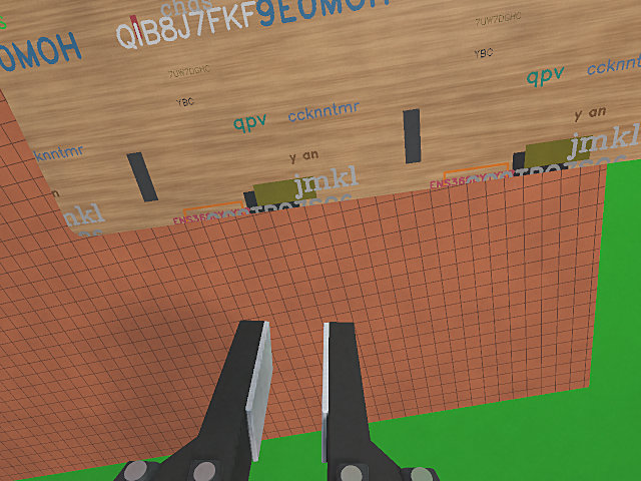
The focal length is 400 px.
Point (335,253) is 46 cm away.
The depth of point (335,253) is 46 cm.
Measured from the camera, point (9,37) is 36 cm away.
